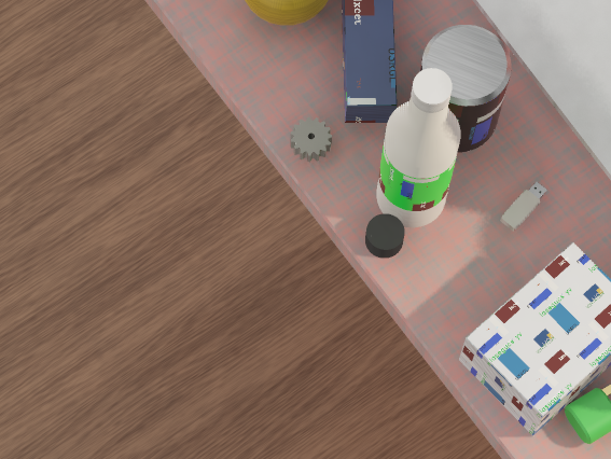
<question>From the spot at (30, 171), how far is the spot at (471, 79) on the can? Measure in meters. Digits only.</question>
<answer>1.08</answer>
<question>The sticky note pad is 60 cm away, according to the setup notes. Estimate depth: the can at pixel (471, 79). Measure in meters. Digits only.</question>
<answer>1.76</answer>
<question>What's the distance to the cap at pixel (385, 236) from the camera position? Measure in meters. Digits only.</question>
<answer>1.8</answer>
